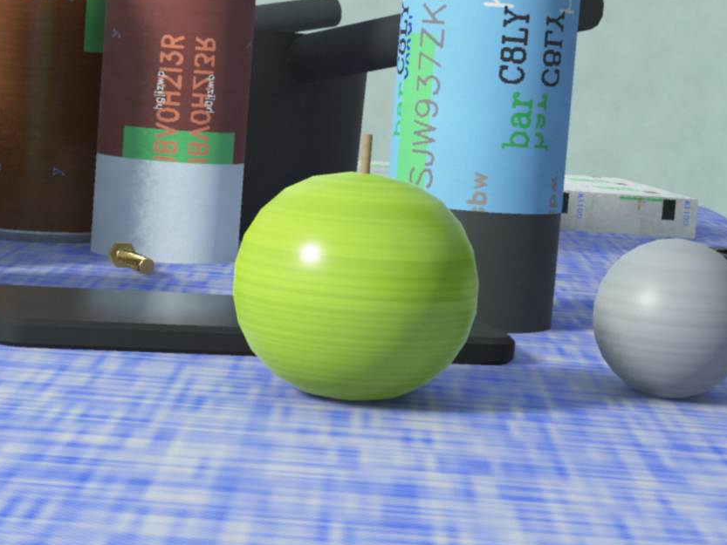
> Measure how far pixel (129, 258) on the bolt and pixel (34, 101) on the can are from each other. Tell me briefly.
Around 0.107 metres, point to point.
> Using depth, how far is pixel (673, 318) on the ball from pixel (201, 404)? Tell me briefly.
They're about 0.131 metres apart.
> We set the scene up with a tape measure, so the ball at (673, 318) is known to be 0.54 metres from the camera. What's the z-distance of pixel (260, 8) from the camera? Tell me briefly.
1.358 metres from the camera.
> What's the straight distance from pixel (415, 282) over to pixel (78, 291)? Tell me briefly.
0.17 metres
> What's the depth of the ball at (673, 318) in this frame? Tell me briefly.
The camera is 0.54 metres from the ball at (673, 318).
